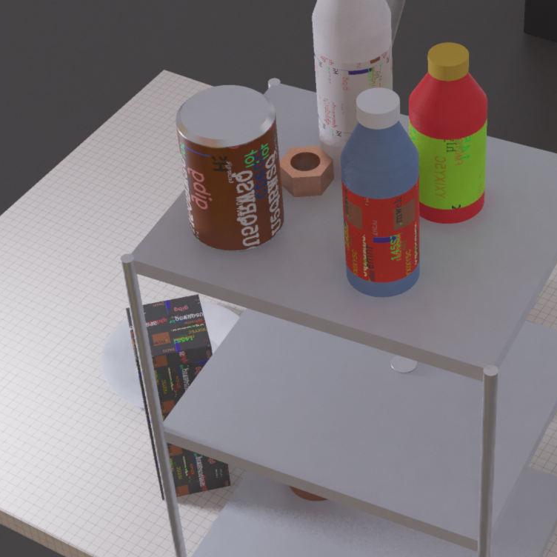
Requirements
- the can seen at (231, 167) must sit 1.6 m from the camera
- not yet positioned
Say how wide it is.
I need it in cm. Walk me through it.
Distance from the camera ≈ 117.7 cm
Edge pixels: (183, 175), (279, 161)
Size in pixels = sqrt((279 - 183)^2 + (175 - 161)^2) = 97 px
Focal length ≈ 1580 px
Physical size = distance from the camera * size in pixels / focal length = 117.7 * 97 / 1580 = 7.2 cm
